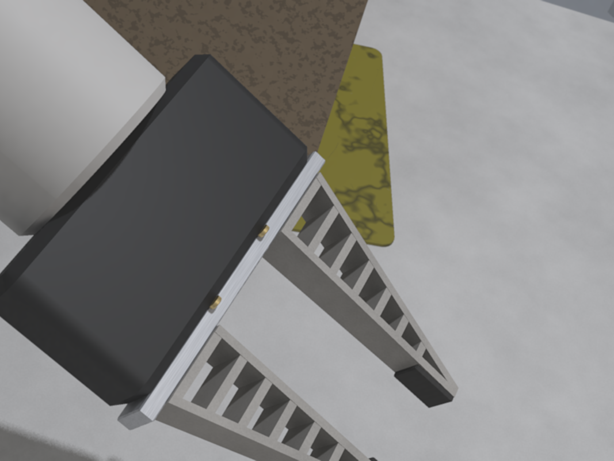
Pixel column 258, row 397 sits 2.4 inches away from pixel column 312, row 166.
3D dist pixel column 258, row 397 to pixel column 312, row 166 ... 2.4 inches
